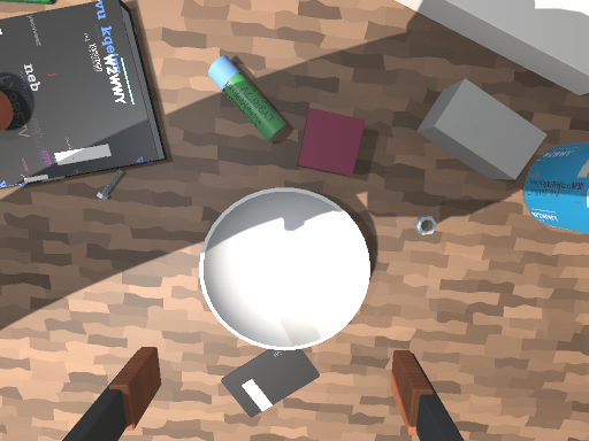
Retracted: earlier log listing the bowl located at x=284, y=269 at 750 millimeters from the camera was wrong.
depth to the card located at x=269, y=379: 287 millimeters
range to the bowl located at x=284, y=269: 264 millimeters
